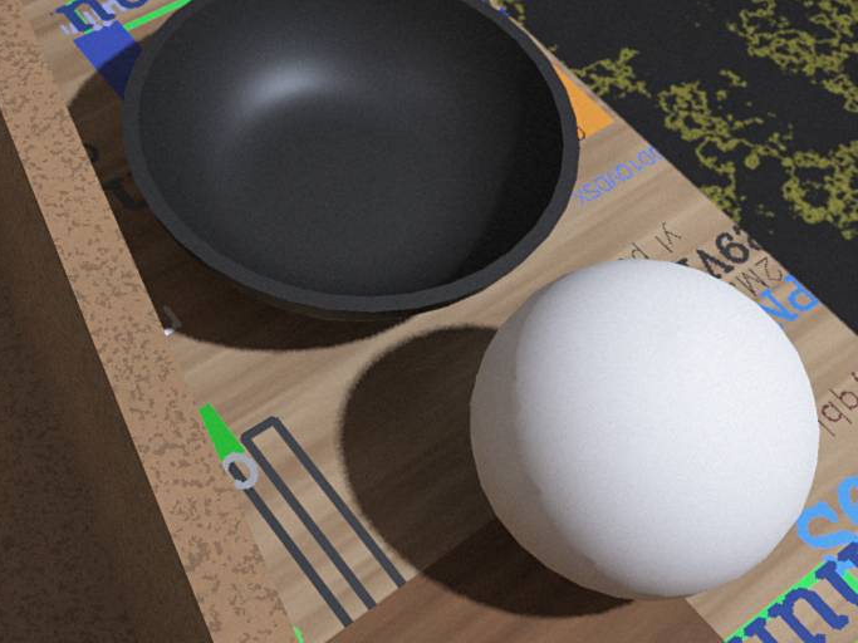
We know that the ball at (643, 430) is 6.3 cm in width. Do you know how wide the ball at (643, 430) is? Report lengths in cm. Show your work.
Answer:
True size ≈ 6.3 cm (your figure)
There's nothing to calculate: the width is 6.3 cm.
